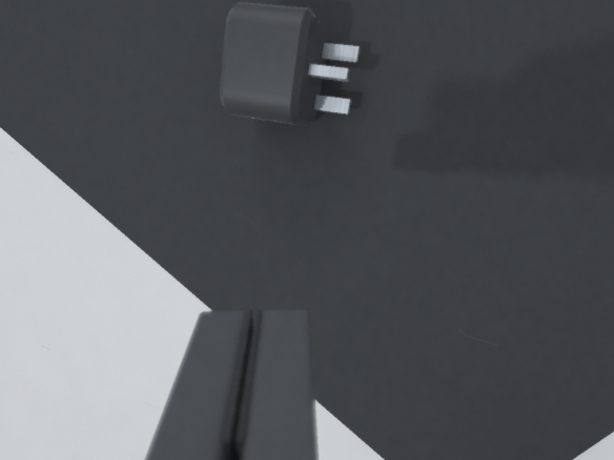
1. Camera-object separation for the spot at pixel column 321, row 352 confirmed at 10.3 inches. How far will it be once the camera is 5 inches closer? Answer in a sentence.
That comes to 5.3 inches.
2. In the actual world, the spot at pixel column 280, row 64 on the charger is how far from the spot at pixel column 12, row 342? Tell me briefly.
Straight line: 12.7 inches.
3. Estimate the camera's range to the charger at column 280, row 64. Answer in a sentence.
The camera is 7.3 inches from the charger at column 280, row 64.
